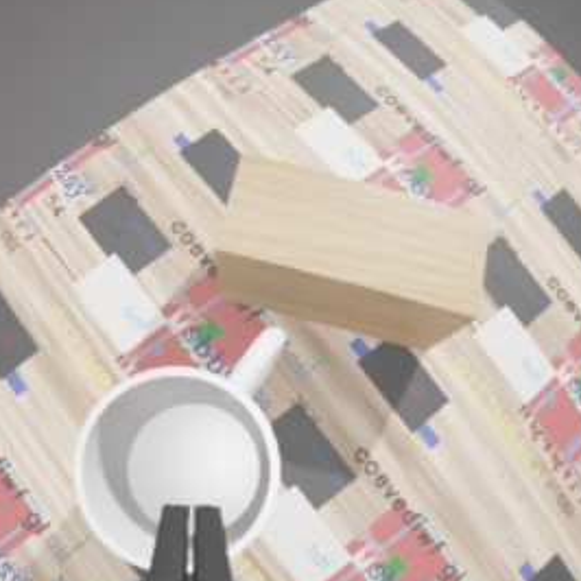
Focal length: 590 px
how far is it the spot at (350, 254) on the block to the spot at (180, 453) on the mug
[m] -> ~0.135 m
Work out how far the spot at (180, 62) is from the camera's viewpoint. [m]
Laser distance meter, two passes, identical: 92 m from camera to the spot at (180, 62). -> 92 m can't be right. It looks like about 1.145 m.
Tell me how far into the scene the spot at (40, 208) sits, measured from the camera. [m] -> ~0.333 m
